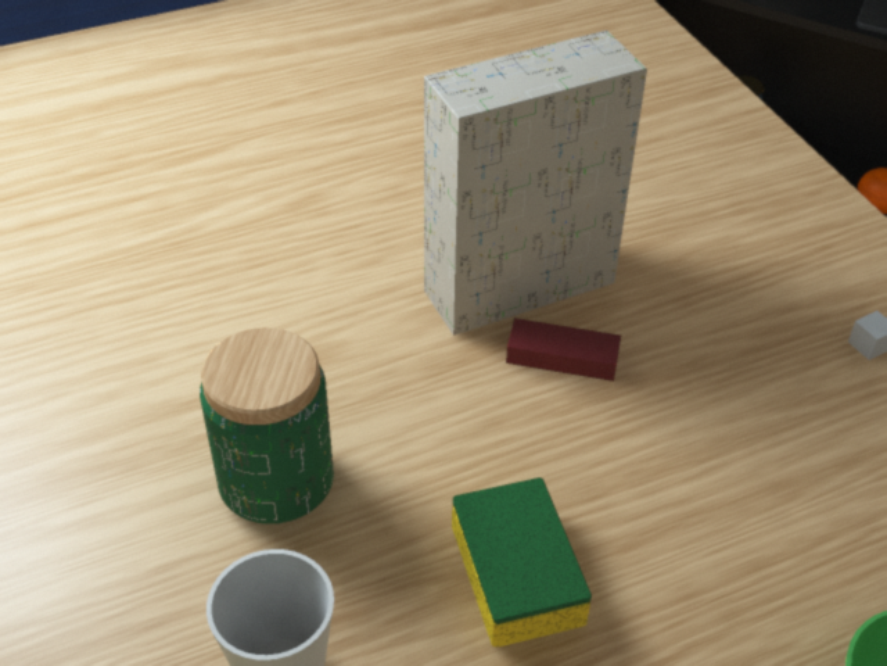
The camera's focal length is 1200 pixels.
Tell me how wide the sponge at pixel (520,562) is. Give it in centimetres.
~7.4 centimeters.
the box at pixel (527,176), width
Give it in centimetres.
~16.9 centimeters.
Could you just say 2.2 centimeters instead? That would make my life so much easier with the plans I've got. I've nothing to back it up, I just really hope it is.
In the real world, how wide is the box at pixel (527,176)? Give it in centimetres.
~16.9 centimeters.
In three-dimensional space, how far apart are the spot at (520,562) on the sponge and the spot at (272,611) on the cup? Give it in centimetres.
~17 centimeters.
